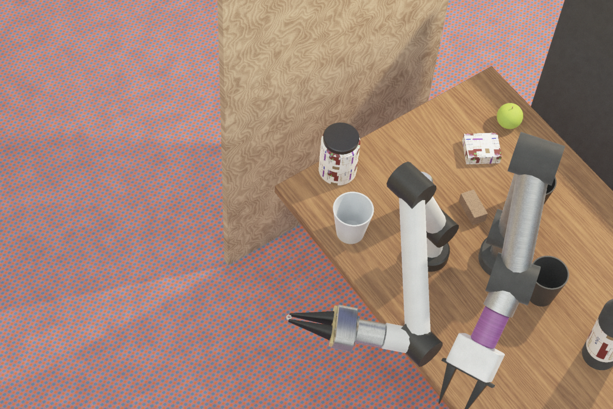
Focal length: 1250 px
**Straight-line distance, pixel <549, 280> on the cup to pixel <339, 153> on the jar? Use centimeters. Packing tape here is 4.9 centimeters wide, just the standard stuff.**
55 centimeters.

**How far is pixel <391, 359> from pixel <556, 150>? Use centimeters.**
121 centimeters.

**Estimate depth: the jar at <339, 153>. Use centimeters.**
281 centimeters.

